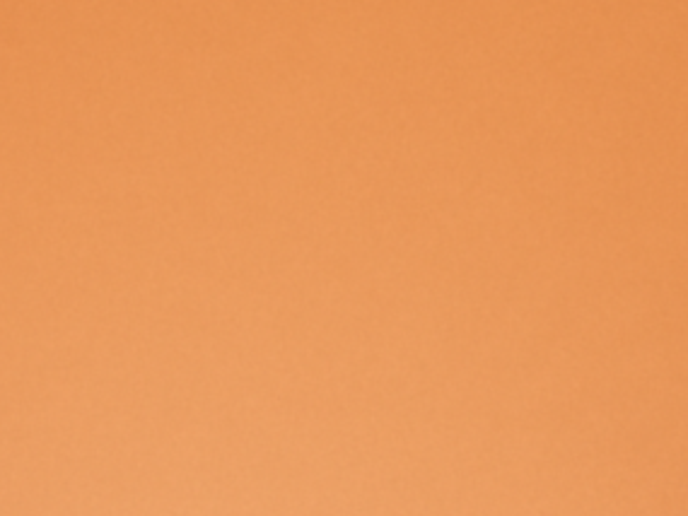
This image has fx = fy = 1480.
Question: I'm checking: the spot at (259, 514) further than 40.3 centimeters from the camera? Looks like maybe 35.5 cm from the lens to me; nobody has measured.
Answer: No.

